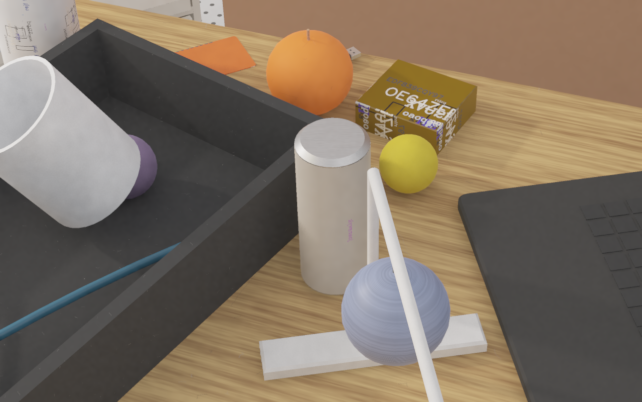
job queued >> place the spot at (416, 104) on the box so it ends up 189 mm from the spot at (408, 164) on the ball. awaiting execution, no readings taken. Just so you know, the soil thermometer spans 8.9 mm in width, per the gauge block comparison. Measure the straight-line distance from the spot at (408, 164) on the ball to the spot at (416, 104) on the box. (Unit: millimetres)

92 mm

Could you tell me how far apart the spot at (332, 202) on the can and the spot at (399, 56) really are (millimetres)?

772 mm

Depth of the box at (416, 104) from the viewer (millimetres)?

1058 mm

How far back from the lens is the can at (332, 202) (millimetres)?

866 mm

